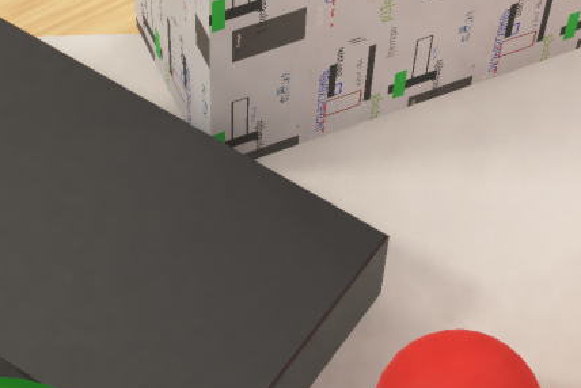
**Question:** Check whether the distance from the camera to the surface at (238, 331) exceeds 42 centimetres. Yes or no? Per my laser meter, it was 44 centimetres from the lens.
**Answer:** Yes.

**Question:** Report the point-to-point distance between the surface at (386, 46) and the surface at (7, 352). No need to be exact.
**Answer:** 15 centimetres.

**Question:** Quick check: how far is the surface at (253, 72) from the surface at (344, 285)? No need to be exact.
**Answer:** 7 centimetres.

